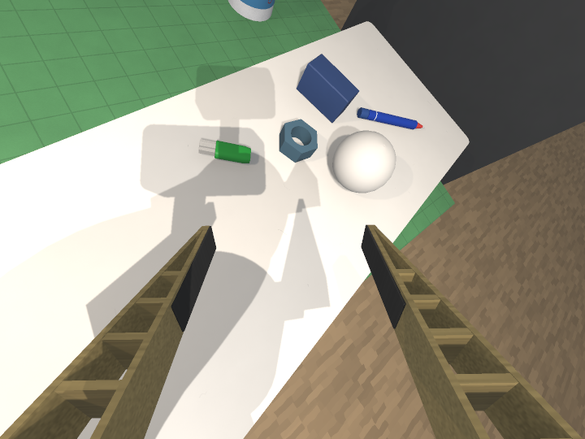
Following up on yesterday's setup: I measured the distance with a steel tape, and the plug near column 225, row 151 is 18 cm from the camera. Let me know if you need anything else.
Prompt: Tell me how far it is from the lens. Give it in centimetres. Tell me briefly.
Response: From what you told me, 18 cm.

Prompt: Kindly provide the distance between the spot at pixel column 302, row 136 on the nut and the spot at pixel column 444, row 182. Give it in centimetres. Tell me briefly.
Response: Straight line: 44.7 cm.

